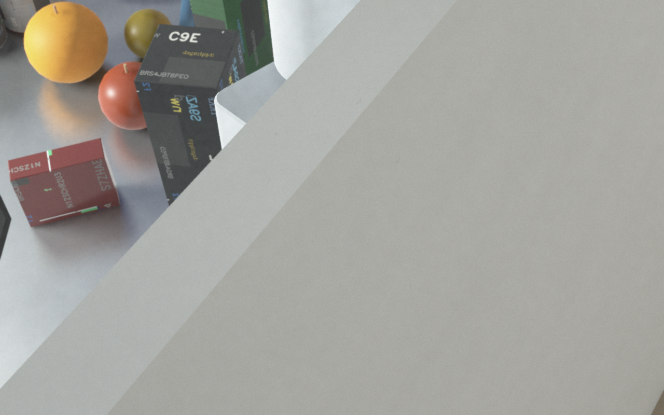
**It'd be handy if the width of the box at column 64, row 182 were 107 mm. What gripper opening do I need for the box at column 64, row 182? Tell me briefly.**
Width-wise, the box at column 64, row 182 comes in at 87 mm.

